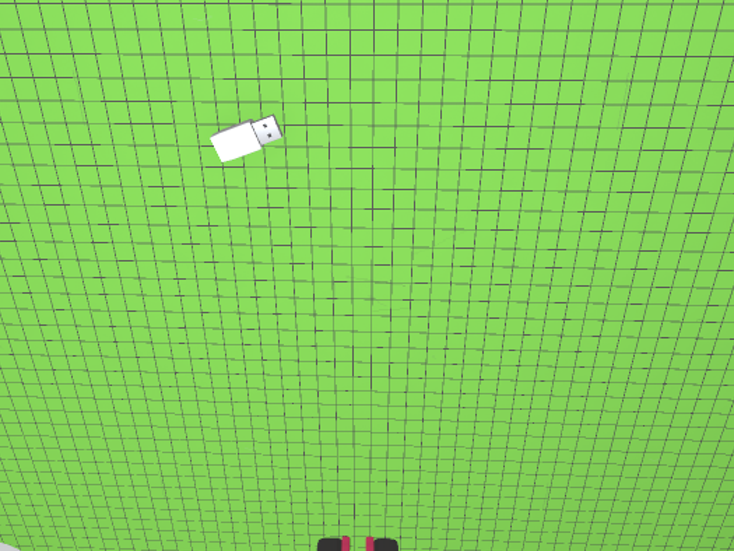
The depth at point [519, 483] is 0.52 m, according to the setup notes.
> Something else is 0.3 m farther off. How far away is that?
0.82 m
